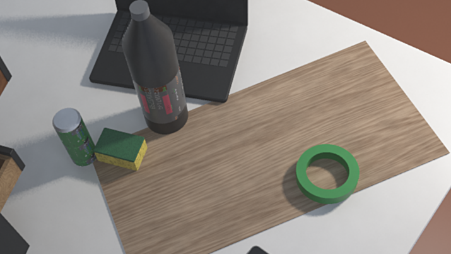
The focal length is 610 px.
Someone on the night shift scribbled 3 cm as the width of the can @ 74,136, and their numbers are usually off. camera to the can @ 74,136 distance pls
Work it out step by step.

Real size ≈ 4.9 cm
Opposite edges: (63, 143), (87, 130)
Size in pixels = √((87 - 63)² + (143 - 130)²) = 27 px
Distance from the camera = focal length × real size / size in pixels = 610 × 4.9 / 27 = 110.7 cm
